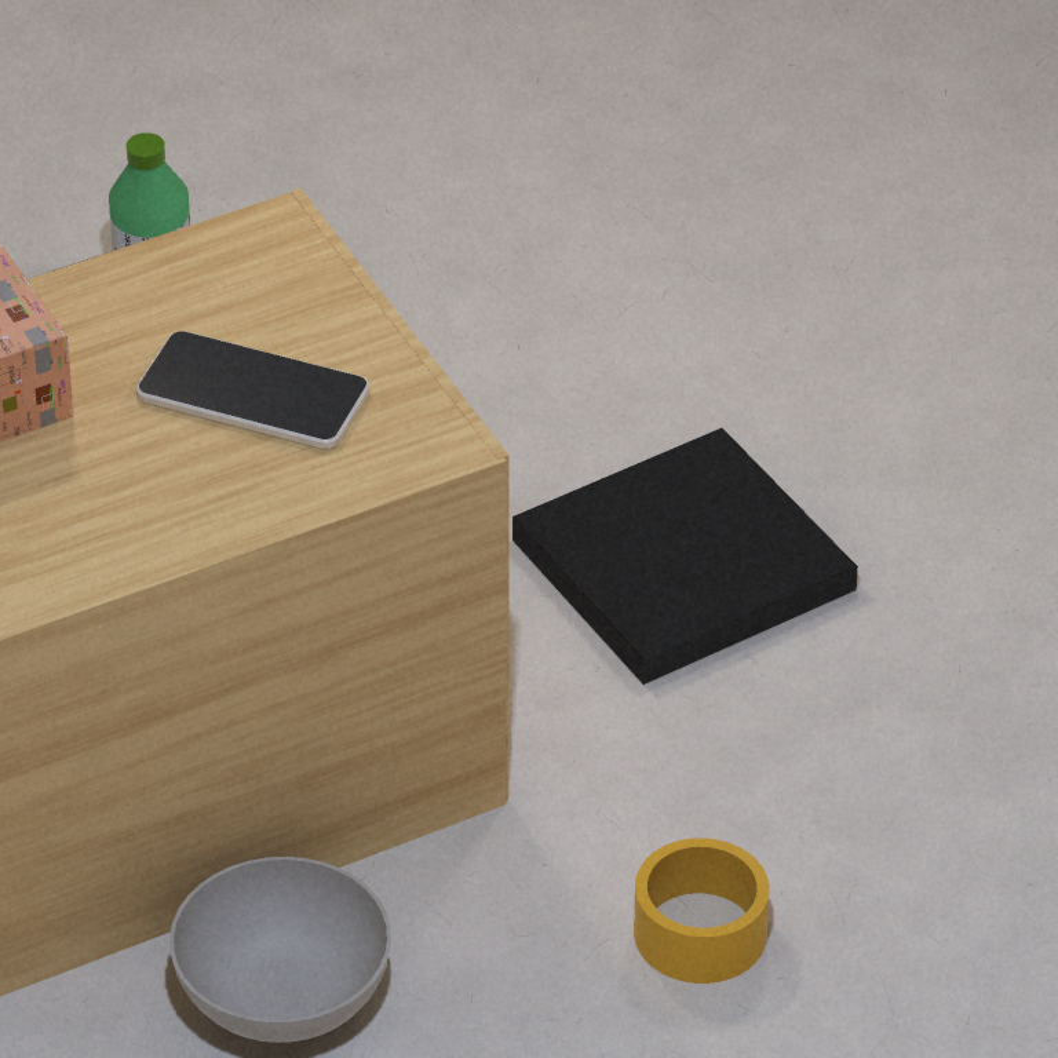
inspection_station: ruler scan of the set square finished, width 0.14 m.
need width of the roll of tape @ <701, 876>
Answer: approximately 0.09 m
